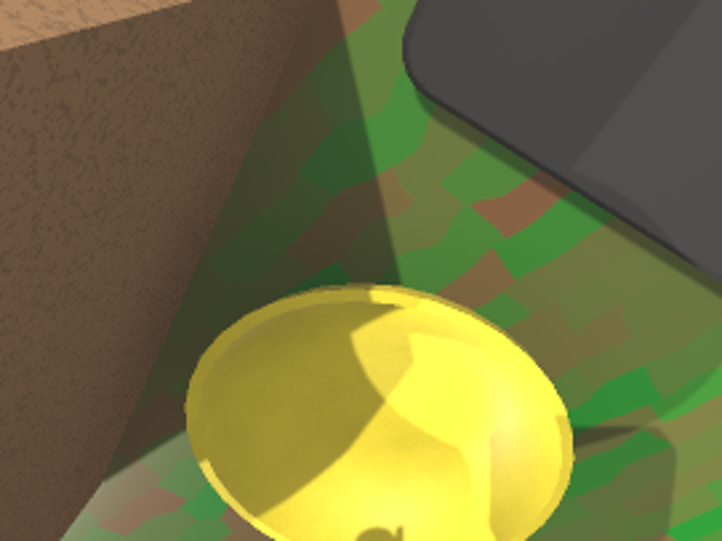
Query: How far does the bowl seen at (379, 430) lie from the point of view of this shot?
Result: 184 millimetres.
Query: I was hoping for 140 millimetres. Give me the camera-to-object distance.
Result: 184 millimetres.
